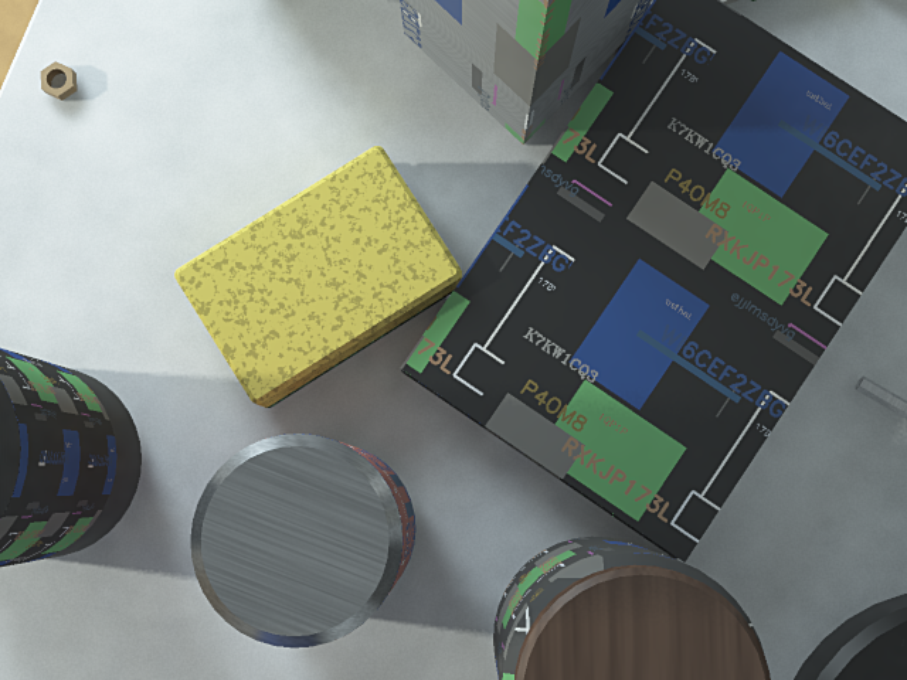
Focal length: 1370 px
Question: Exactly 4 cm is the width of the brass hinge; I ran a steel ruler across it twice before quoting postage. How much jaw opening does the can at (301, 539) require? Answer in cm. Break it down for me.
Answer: Distance from the camera ≈ 42.4 cm
Edge pixels: (203, 492), (393, 587)
Size in the image = √((393 − 203)² + (587 − 492)²) = 212 px
Physical size = distance from the camera × size in the image ÷ focal length = 42.4 × 212 ÷ 1370 = 6.6 cm
